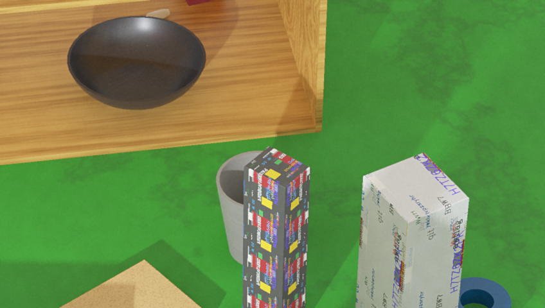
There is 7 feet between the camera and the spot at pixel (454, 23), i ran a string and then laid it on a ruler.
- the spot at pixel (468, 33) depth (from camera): 7 feet
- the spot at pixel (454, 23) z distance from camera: 7 feet
